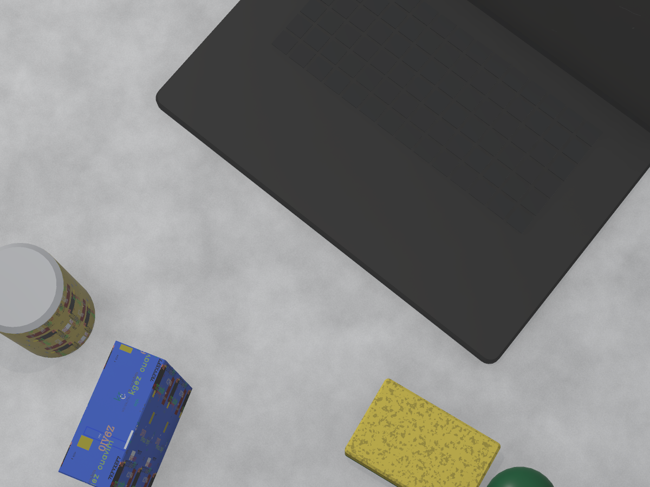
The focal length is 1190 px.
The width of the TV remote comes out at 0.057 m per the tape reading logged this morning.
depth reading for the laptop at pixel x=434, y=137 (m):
0.981
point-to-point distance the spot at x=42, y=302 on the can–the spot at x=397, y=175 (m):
0.308
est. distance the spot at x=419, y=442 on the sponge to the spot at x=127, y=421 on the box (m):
0.232
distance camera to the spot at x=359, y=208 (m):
0.968
